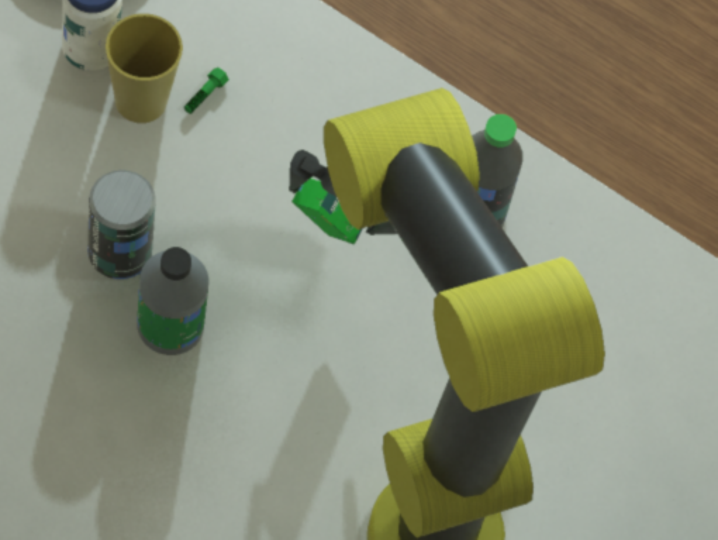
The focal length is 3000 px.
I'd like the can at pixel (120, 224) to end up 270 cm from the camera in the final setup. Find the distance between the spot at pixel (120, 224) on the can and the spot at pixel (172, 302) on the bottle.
around 9 cm

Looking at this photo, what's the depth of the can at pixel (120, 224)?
around 294 cm

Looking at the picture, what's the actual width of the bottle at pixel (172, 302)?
around 7 cm

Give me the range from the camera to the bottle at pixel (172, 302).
around 291 cm

